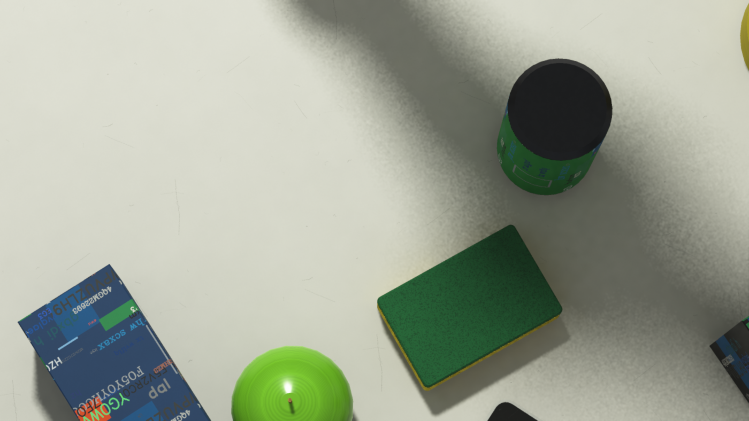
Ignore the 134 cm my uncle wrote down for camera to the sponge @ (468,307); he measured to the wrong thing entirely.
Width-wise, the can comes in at 6 cm.
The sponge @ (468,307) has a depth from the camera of 141 cm.
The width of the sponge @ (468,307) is 7 cm.
